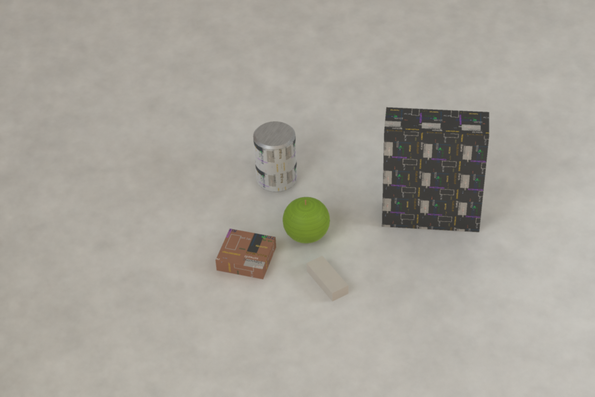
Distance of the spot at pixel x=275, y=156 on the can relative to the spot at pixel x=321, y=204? about 0.13 m
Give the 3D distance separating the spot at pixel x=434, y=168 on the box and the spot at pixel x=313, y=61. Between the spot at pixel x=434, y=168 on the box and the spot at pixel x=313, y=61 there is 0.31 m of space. 0.31 m
